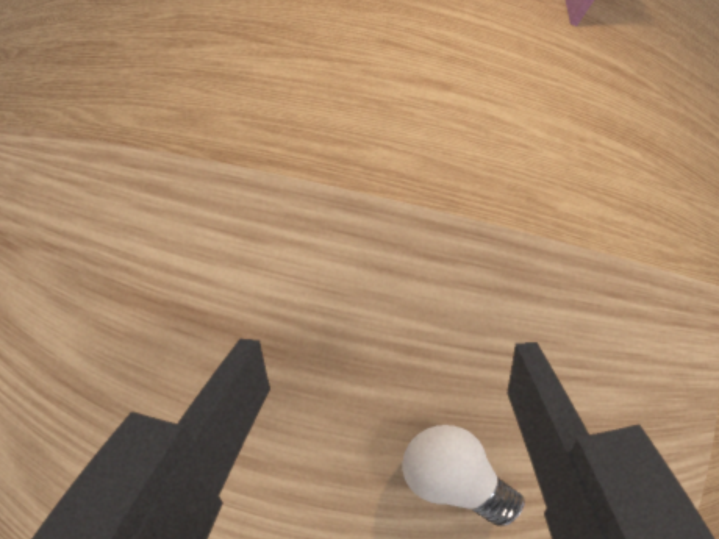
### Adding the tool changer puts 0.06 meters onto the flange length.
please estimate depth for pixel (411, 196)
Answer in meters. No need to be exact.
0.91 meters

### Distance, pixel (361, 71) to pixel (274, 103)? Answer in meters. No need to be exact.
0.29 meters

